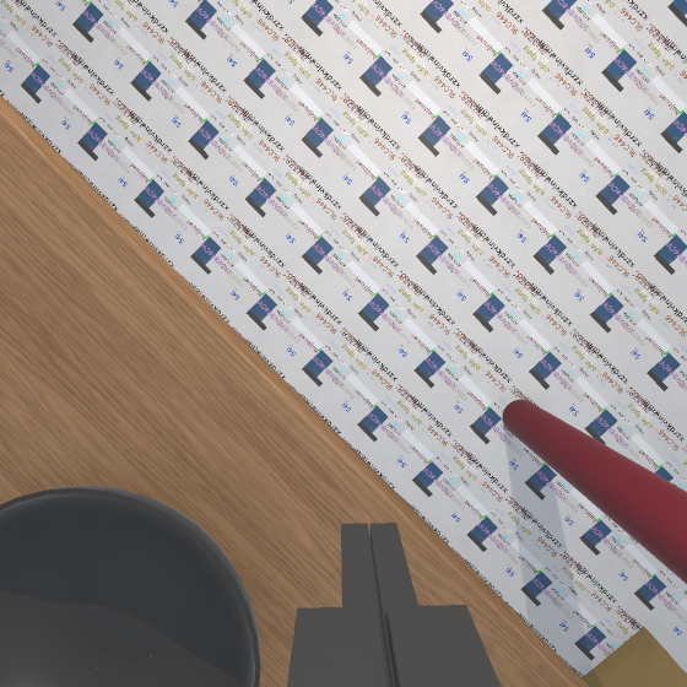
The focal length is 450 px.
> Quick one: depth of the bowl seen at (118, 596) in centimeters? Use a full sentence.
The camera sees the bowl seen at (118, 596) at a depth of 29.9 cm.
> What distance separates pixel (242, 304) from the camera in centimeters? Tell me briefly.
The distance between the lens and pixel (242, 304) is 113.8 cm.
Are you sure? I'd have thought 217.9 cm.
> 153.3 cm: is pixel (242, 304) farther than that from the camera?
Nope.
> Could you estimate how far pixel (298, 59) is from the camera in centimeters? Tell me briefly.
Pixel (298, 59) sits 108.4 cm from the camera.
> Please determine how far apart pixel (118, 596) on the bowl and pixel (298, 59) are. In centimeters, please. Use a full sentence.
Measured point to point, pixel (118, 596) on the bowl and pixel (298, 59) are 116.3 cm apart.
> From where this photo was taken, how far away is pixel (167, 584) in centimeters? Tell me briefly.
Pixel (167, 584) sits 29.6 cm from the camera.
